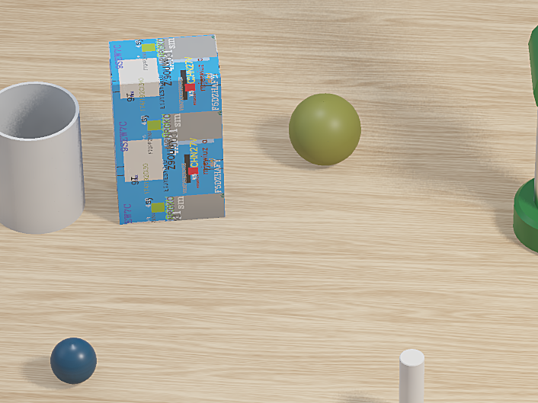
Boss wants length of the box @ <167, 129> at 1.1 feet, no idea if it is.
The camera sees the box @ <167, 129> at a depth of 9.9 feet.
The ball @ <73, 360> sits 9.5 feet from the camera.
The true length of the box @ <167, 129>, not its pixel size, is 0.6 feet.
